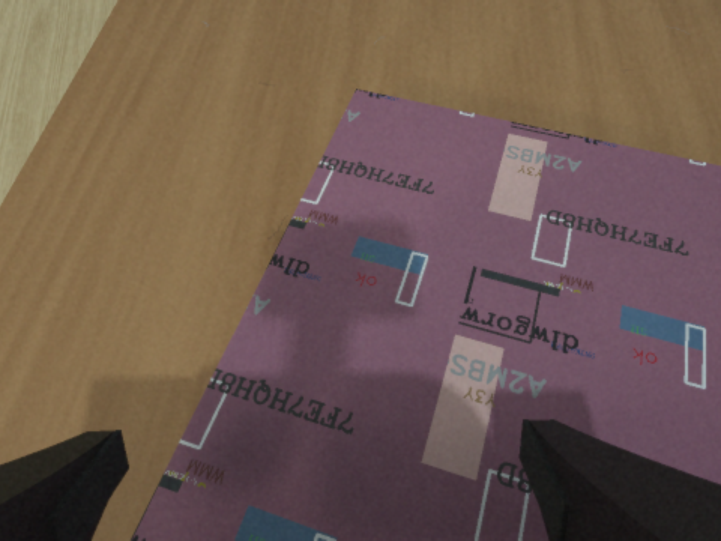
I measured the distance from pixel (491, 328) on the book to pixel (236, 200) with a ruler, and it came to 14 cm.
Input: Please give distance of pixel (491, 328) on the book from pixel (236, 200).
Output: I get 14 cm.
